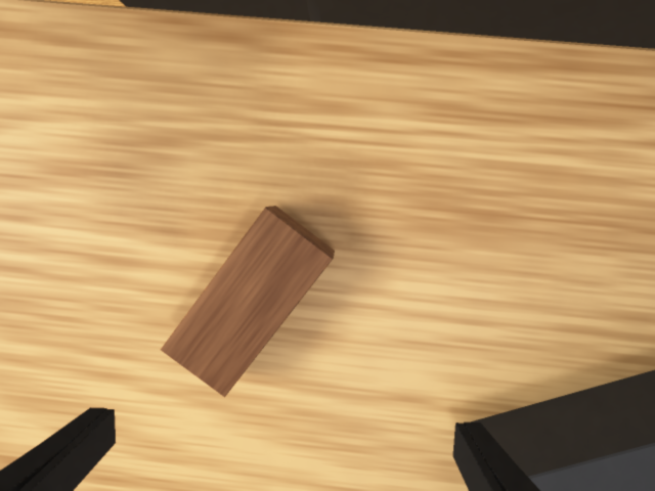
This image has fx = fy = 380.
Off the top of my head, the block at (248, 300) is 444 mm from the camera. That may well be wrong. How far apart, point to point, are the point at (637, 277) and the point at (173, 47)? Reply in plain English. Around 299 mm.
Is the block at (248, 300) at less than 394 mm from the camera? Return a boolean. true
